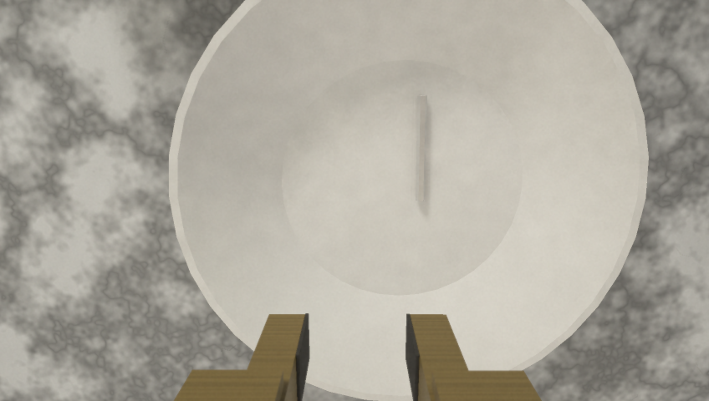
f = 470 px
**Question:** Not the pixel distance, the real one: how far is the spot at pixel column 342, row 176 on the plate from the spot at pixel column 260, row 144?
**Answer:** 0.034 meters.

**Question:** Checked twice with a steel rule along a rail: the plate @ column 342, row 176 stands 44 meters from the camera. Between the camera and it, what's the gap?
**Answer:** That 44 meters doesn't fit this picture. I'd estimate 0.184 meters.

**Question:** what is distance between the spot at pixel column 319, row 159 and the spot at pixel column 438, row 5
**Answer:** 0.07 meters.

